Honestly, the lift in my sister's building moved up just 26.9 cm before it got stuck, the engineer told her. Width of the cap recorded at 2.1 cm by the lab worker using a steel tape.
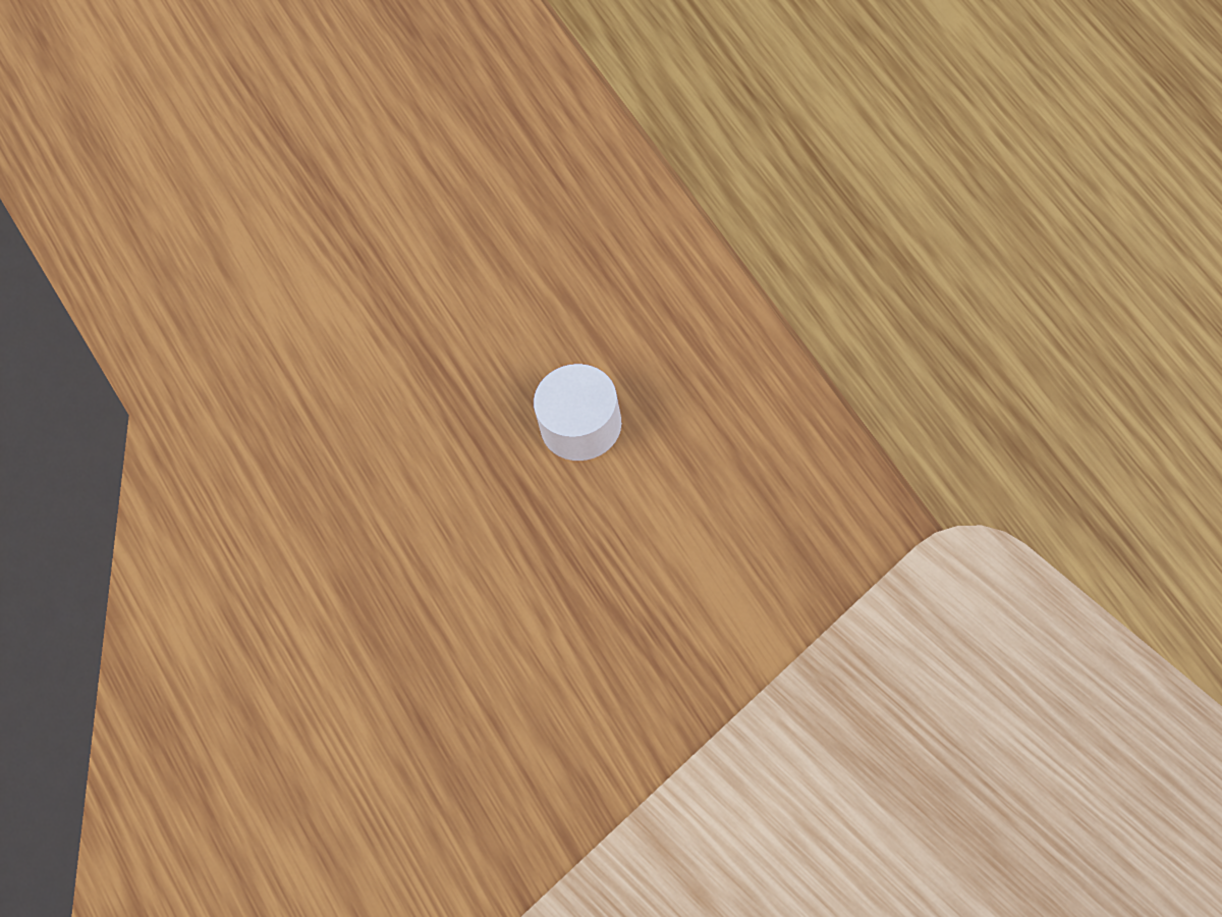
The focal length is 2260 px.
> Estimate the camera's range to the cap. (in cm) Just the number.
57.5
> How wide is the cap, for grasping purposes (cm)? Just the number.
2.1
